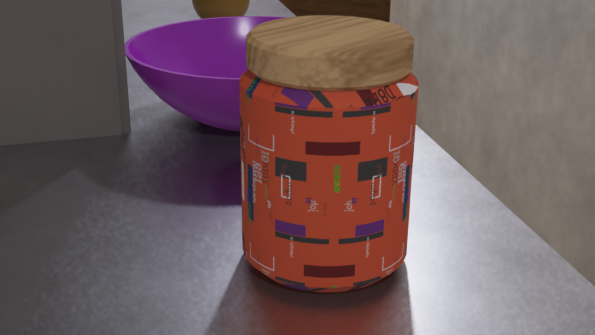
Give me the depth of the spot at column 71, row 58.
Roughly 48.2cm from the viewpoint.
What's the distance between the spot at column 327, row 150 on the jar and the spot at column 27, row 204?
About 18.7cm.
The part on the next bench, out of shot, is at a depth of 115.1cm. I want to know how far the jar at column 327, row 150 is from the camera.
30.6cm, roughly.
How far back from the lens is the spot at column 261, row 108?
31.1cm, roughly.
